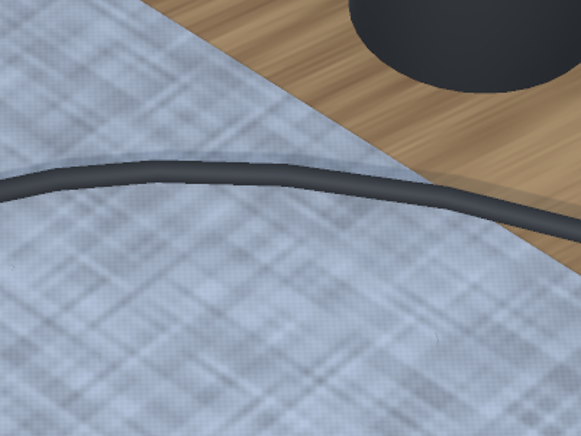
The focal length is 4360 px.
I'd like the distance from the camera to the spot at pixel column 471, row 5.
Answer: Maybe 1.24 m.
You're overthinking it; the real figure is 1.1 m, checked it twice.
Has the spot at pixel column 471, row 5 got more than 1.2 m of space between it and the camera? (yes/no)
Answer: no
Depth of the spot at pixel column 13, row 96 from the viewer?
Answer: The depth is 1.11 m.
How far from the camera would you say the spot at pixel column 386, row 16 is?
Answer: The camera is 1.12 m from the spot at pixel column 386, row 16.
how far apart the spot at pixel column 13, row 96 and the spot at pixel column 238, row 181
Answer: Straight line: 0.07 m.
